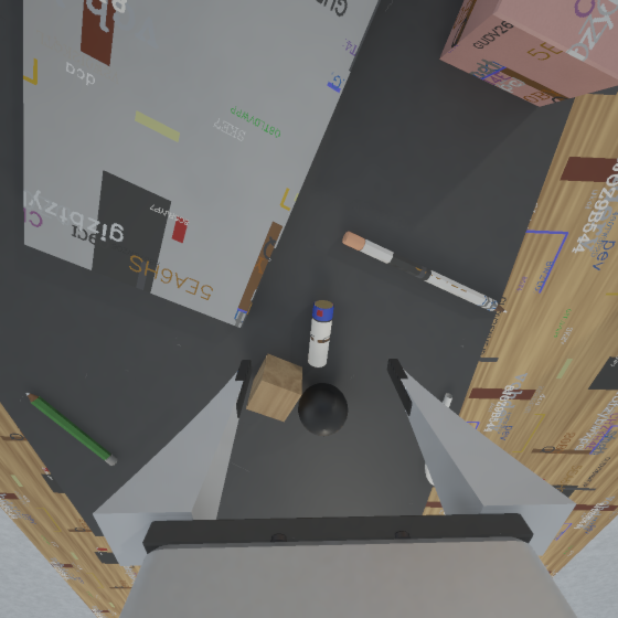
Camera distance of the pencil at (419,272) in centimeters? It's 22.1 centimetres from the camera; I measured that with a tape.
22.1 centimeters
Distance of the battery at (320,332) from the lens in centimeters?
around 23.8 centimeters
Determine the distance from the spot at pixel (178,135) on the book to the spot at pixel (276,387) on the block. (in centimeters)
around 20 centimeters
